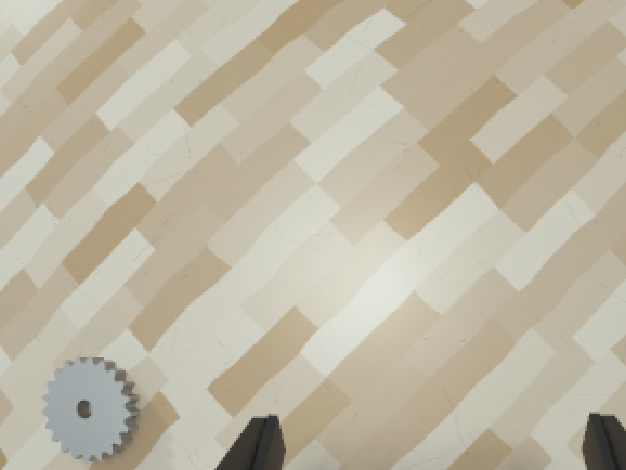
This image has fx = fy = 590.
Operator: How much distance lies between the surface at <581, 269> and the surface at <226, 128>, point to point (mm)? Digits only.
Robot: 158
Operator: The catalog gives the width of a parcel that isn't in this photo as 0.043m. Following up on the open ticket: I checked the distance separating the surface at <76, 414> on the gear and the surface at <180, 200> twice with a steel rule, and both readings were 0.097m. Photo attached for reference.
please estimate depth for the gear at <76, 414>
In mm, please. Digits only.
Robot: 221
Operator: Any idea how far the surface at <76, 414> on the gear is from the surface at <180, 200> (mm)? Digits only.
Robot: 97
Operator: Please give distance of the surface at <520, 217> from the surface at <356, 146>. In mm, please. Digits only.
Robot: 73
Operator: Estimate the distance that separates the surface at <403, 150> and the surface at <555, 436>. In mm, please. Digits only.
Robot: 130
